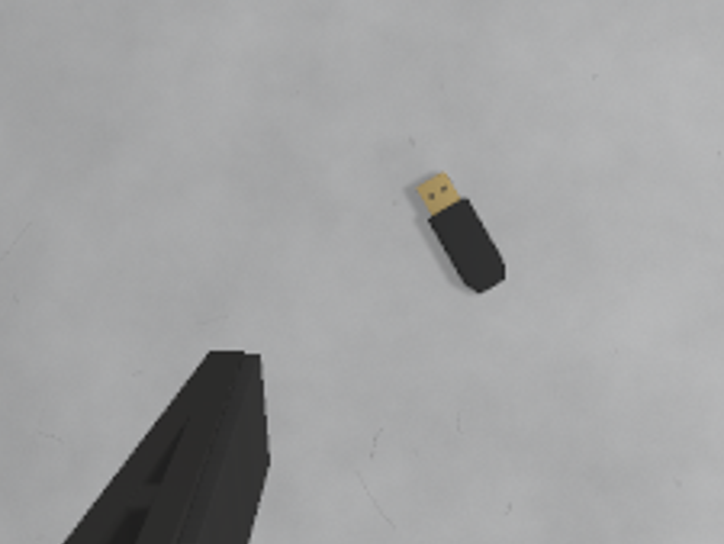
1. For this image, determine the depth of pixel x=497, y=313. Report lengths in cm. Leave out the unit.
38.8
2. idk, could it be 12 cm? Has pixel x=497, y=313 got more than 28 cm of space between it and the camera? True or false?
True
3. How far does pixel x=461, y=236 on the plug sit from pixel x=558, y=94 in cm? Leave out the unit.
6.3
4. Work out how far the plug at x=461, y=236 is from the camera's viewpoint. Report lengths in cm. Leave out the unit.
38.2
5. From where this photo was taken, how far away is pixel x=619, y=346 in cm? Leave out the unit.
38.1
